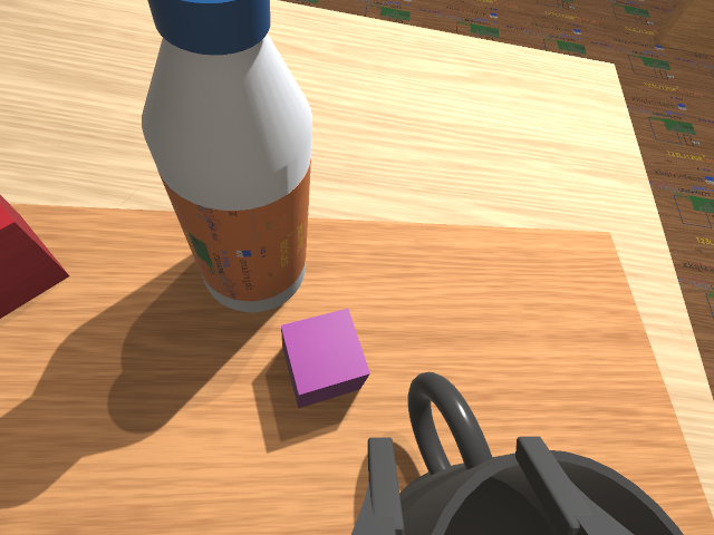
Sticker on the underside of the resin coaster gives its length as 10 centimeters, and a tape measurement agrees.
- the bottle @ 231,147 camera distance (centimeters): 12.6
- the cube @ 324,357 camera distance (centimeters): 18.7
